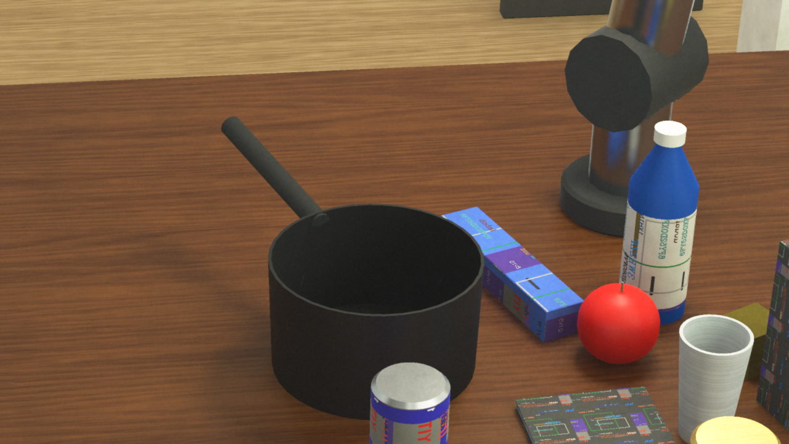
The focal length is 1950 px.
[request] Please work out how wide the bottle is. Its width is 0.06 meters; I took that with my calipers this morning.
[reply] 0.06 meters
